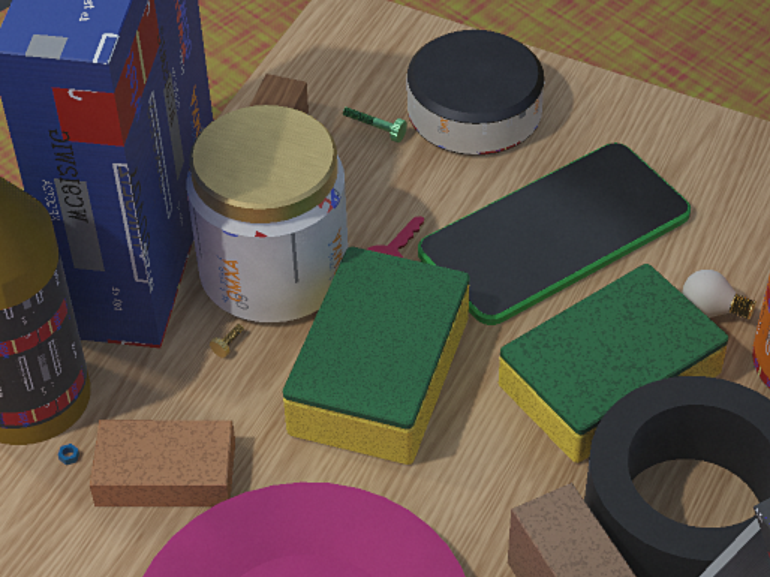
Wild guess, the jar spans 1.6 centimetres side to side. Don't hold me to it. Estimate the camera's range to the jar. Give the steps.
Real span ≈ 8.2 cm
Opposite edges: (192, 219), (344, 207)
Span in pixels = sqrt((344 - 192)^2 + (219 - 207)^2) = 152 px
Focal length ≈ 1750 px
Depth = focal length * real span / span in pixels = 1750 * 8.2 / 152 = 94.4 cm
